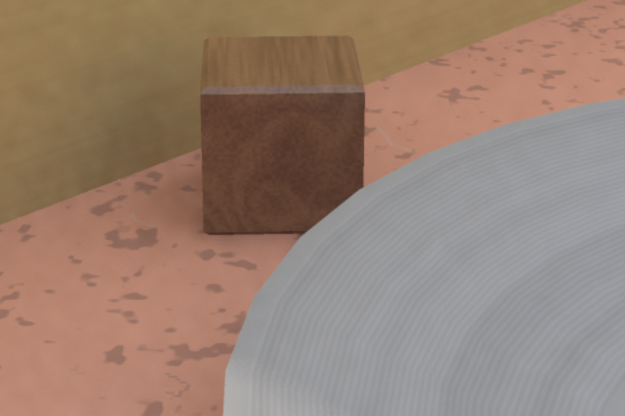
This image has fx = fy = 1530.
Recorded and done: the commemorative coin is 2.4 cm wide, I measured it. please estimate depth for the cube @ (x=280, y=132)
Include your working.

Real size ≈ 3.0 cm
Edge pixels: (201, 136), (364, 134)
Apparent size = √((364 − 201)² + (136 − 134)²) = 163 px
Distance from the camera = focal length × real size / apparent size = 1530 × 3.0 / 163 = 28.2 cm
